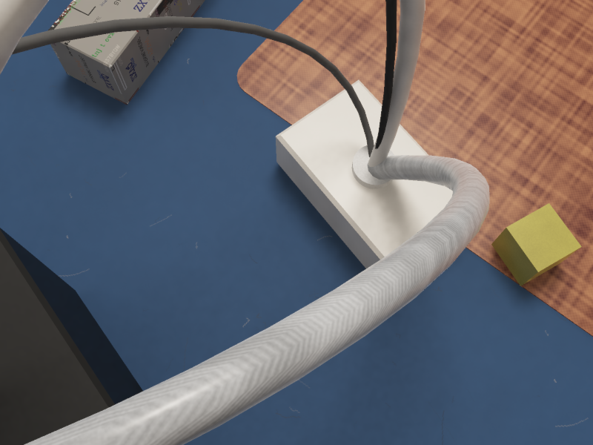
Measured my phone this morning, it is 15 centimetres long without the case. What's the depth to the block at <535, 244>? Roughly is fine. around 34 centimetres
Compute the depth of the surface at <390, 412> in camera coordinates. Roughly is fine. around 33 centimetres
